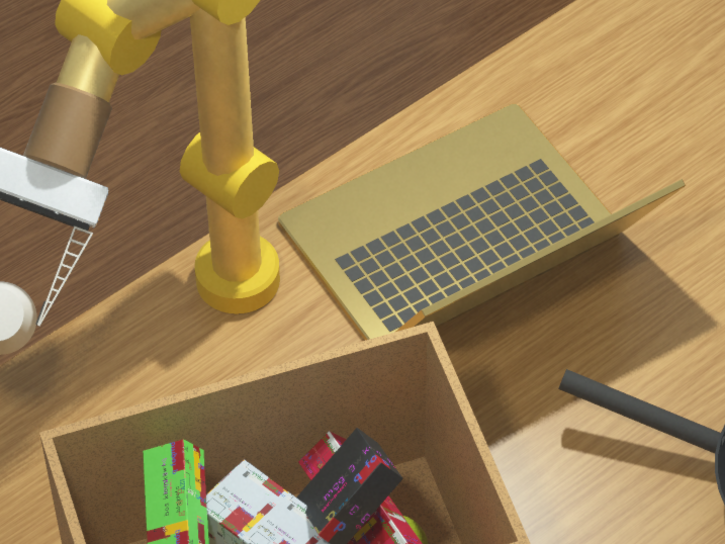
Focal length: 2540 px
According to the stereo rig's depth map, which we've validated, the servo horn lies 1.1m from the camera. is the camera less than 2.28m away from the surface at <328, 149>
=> no
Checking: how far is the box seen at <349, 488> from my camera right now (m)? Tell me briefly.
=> Around 2.29m.
